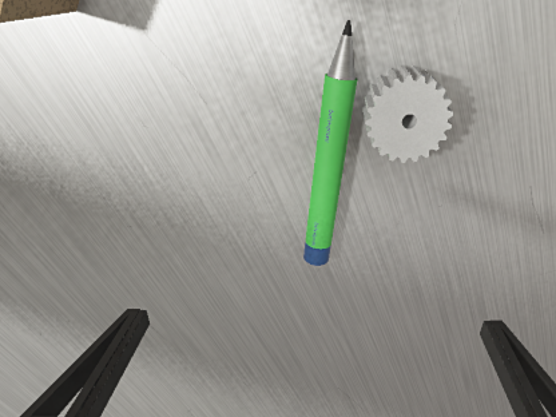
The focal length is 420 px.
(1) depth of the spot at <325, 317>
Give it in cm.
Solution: The depth is 26.6 cm.
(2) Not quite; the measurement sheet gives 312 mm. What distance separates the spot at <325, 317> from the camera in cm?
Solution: 31.2 cm, as you mentioned.
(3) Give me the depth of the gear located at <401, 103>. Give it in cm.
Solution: The camera is 20.8 cm from the gear located at <401, 103>.
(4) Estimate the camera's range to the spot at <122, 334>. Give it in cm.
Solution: 10 cm.
